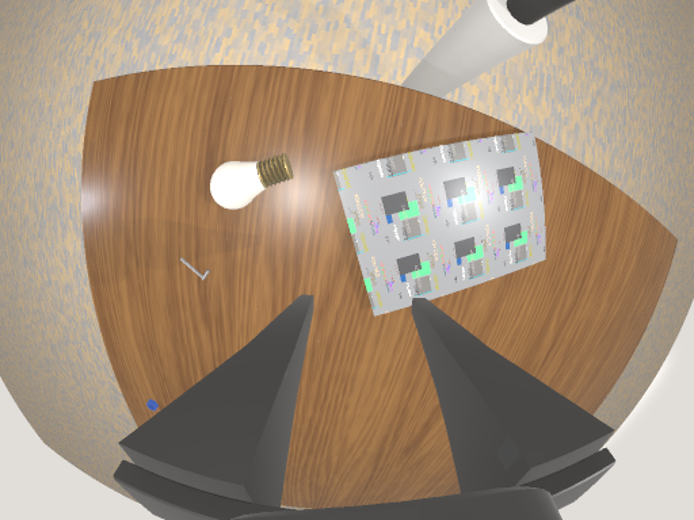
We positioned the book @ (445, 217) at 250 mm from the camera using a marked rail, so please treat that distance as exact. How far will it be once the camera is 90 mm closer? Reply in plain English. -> It works out to 160 mm.
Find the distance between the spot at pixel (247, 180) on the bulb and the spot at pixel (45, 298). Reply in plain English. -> It comes to 1962 mm.
